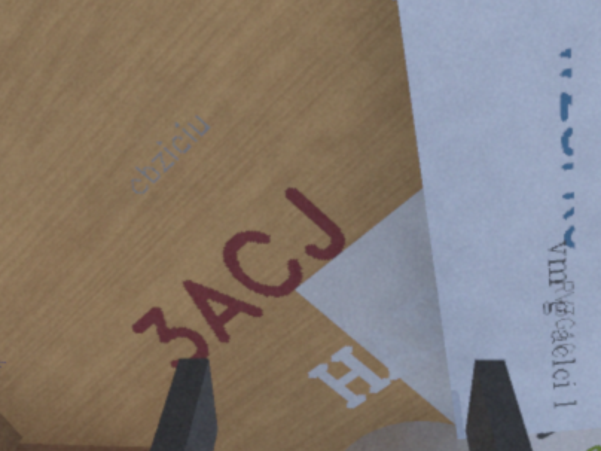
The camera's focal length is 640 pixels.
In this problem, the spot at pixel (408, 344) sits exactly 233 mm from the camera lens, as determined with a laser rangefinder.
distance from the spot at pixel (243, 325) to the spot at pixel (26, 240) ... 81 mm
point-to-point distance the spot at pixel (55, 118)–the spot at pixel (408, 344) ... 142 mm
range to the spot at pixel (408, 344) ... 233 mm
